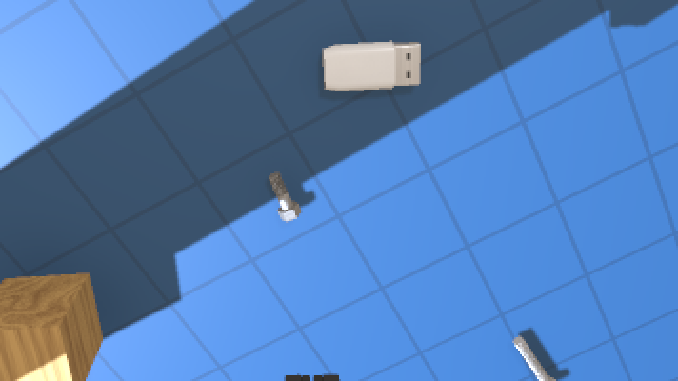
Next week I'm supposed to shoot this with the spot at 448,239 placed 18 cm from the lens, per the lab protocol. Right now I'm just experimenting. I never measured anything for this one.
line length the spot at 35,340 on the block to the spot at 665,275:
32.1 cm
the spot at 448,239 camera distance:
29.1 cm
